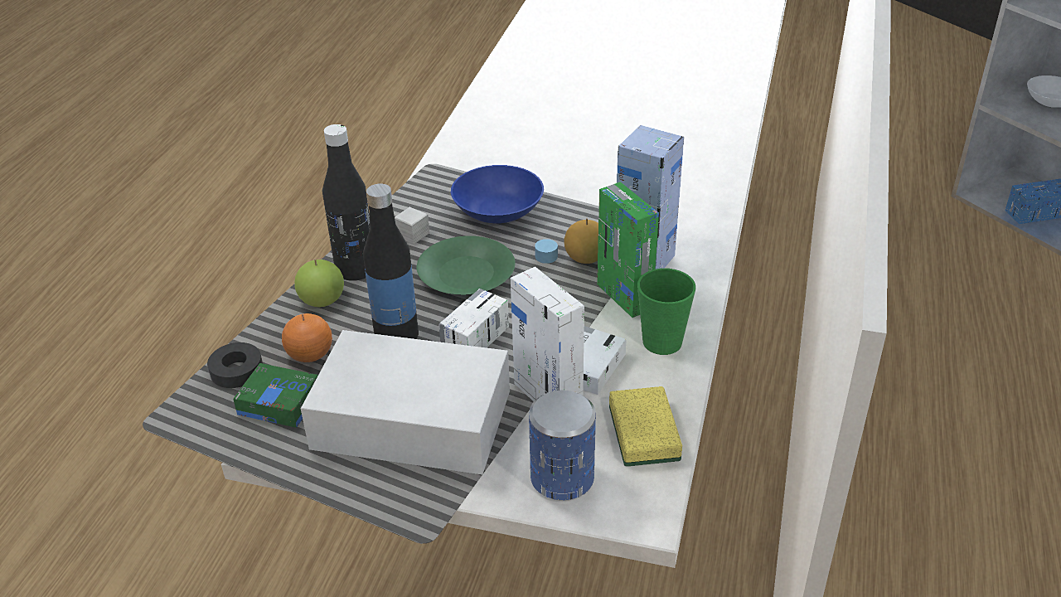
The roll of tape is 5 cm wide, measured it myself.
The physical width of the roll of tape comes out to 5 cm.
